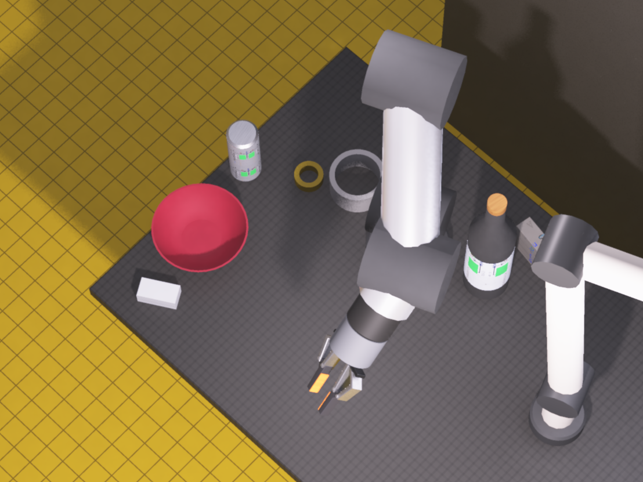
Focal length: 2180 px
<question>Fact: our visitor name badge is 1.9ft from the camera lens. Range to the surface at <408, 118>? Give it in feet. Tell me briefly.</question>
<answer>Somewhere near 9.7ft.</answer>
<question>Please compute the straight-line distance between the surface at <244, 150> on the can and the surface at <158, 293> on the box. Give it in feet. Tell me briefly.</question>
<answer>approx 0.9ft</answer>
